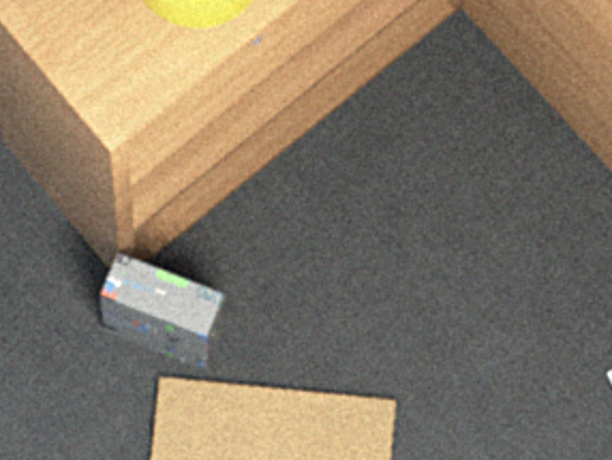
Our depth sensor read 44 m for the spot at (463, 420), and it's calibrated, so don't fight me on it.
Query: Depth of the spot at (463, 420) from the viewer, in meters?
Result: Roughly 3.17 m. The 44 m figure must have the wrong number or unit.
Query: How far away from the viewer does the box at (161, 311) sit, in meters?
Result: Around 3 m.
